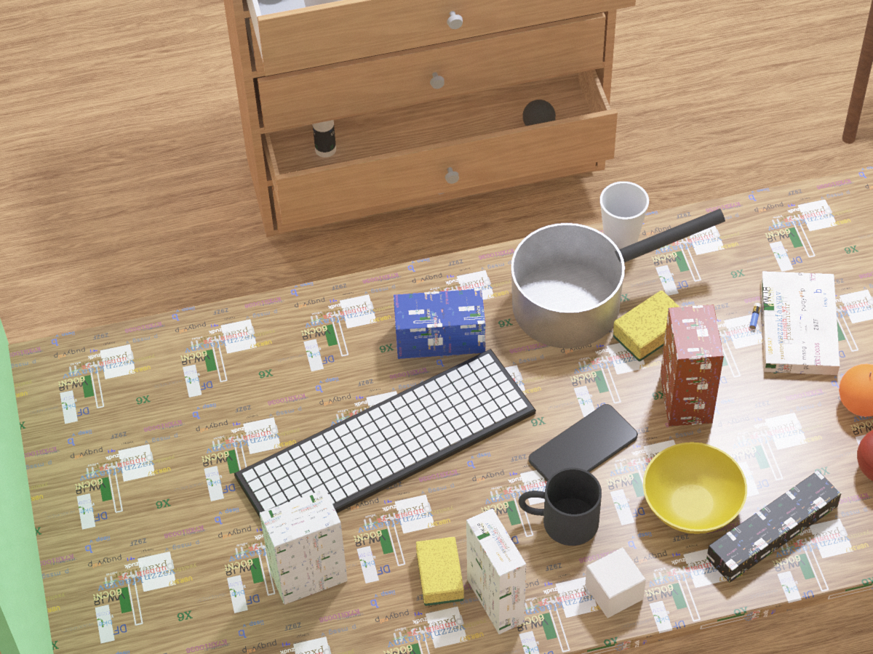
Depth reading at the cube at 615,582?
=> 2.7 metres.
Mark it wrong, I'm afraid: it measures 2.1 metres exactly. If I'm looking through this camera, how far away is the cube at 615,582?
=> 2.1 metres.
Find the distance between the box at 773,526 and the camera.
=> 2.2 metres.
